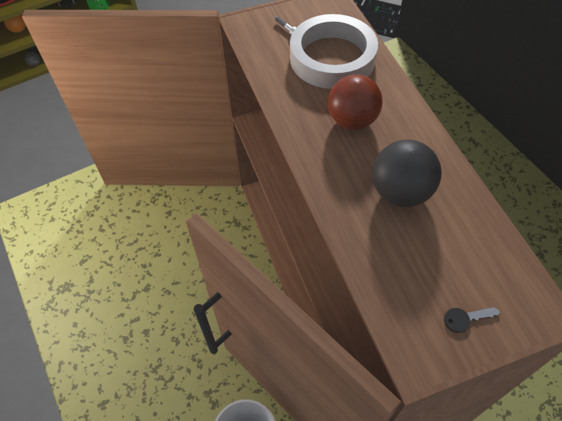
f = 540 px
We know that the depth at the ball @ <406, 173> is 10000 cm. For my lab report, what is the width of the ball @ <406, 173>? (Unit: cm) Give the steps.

10000 cm can't be right, so I'll go by the picture.
Distance ≈ 49.4 cm
Opposite edges: (382, 197), (431, 148)
Size in the image = √((431 - 382)² + (197 - 148)²) = 69 px
Physical size = distance · size in the image / focal length = 49.4 · 69 / 540 = 6.3 cm
